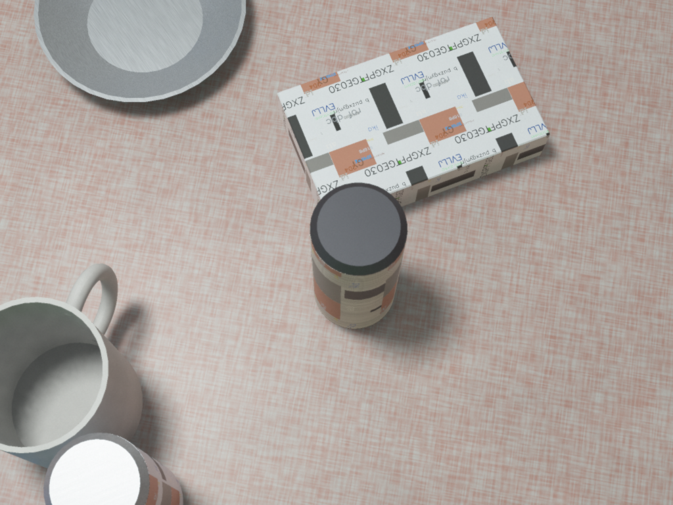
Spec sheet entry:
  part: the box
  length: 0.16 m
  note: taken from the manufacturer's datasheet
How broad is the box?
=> 0.099 m.
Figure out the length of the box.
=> 0.16 m.
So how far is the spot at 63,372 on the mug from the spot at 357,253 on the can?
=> 0.232 m.
